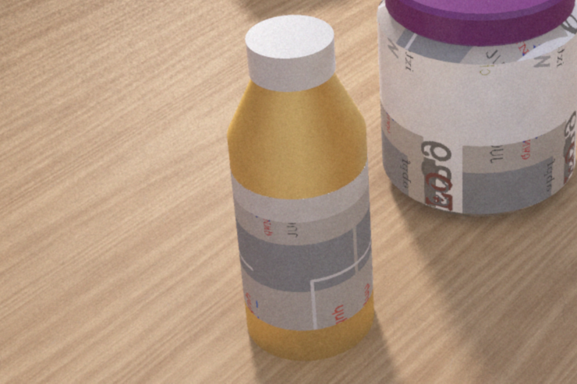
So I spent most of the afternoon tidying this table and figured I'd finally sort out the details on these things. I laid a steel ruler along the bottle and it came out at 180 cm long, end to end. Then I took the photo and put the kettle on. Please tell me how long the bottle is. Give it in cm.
That 180 cm doesn't fit this picture. I'd estimate 13.1 cm.
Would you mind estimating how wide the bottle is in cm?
4.8 cm
